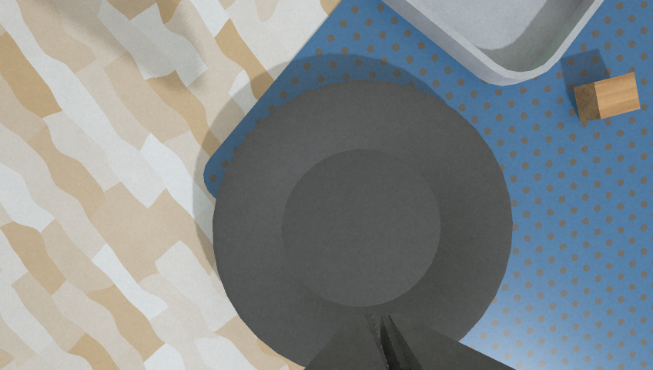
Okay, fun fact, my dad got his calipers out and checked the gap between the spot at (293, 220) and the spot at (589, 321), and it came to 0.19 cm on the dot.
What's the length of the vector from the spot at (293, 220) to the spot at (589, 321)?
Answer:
I think there's been a mix-up: it looks like 0.189 meters, not 0.19 cm.
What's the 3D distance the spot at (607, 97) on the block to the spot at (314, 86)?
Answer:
around 0.156 meters
